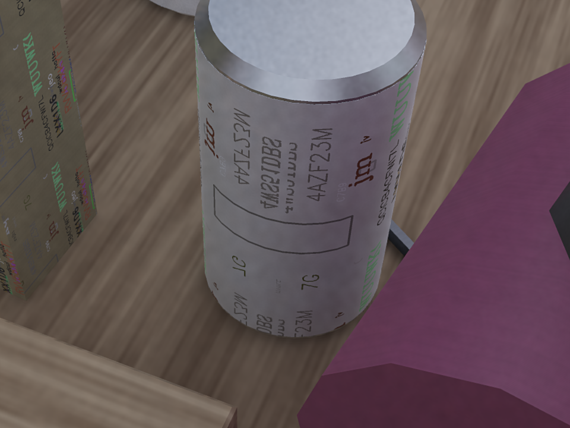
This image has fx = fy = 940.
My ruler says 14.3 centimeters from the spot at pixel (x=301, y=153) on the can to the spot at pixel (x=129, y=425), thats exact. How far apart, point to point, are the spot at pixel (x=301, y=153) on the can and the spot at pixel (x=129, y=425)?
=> 14.3 centimeters
